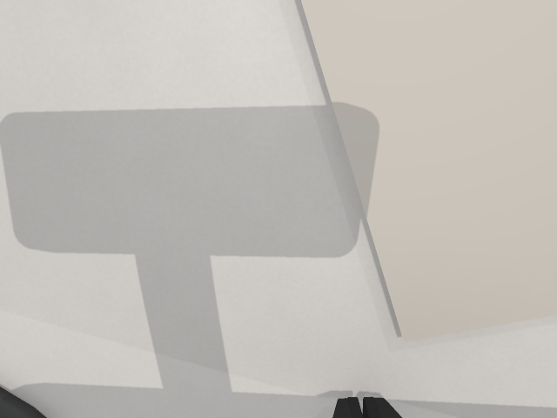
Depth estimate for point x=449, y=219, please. 9cm
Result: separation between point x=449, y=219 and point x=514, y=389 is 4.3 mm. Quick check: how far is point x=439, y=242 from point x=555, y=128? 2.6cm
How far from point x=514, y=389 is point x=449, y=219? About 4.3cm, going by the photo. Is 4.3 mm a typo?
